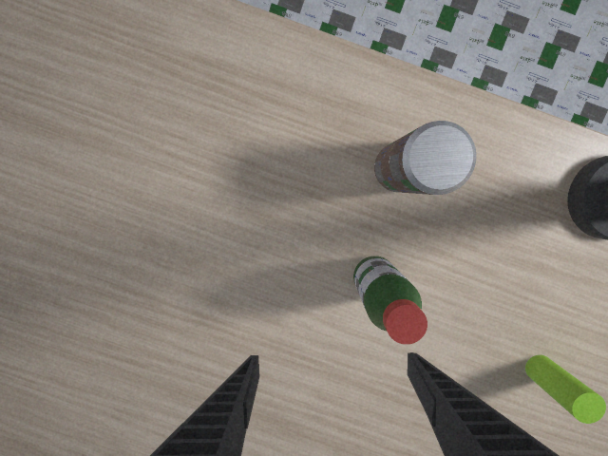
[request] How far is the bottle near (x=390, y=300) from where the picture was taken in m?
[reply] 0.283 metres
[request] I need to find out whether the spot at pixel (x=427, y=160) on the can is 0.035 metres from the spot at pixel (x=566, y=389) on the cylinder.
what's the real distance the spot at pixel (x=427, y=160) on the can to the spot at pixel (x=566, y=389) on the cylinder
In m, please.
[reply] 0.277 metres
